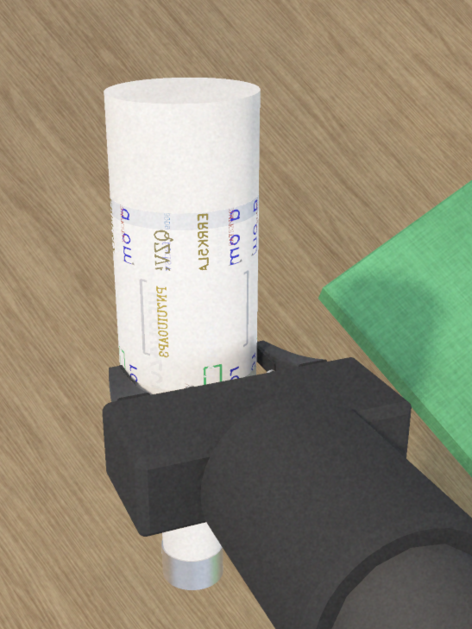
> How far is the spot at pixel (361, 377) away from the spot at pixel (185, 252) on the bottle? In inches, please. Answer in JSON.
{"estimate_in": 3.2}
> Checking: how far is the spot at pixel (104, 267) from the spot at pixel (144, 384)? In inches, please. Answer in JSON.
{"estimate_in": 56.1}
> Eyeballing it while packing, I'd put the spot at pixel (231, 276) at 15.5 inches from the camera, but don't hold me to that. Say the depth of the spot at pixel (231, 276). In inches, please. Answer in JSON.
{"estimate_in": 14.1}
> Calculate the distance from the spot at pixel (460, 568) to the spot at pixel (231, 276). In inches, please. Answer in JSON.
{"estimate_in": 6.3}
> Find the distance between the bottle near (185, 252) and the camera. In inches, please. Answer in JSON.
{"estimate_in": 13.7}
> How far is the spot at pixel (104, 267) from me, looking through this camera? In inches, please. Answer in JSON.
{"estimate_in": 70}
